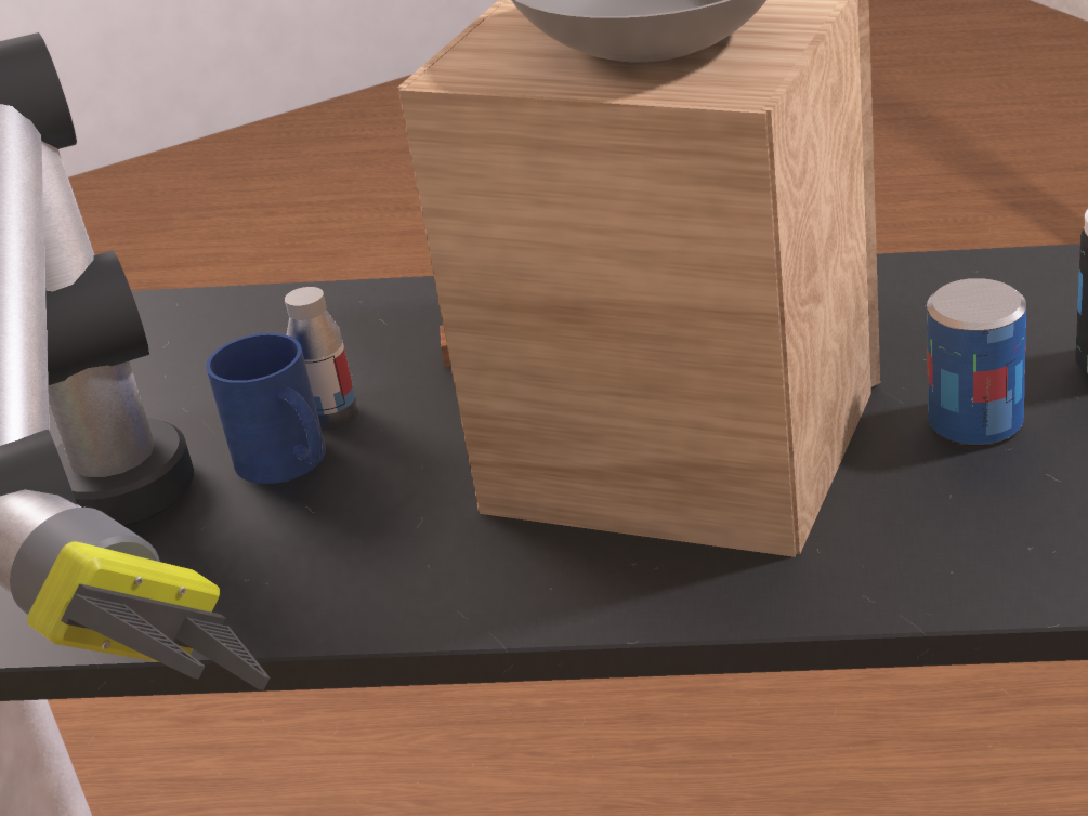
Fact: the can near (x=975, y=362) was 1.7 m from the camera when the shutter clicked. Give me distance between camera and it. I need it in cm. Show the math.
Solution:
Depth = 170.0 cm (given)
Answer: 170.0 cm
